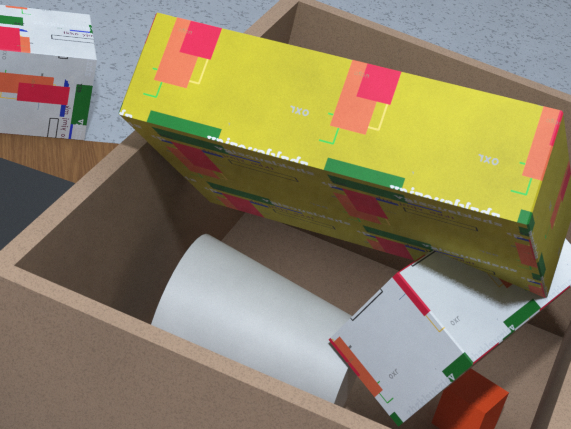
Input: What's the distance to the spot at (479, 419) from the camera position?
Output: 81.3 cm
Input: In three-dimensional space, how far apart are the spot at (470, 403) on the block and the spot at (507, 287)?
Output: 10.5 cm
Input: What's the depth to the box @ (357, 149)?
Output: 63.1 cm
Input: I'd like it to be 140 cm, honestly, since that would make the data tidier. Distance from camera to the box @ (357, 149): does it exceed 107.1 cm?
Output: no
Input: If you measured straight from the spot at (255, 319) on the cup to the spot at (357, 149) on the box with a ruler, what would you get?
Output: 16.5 cm
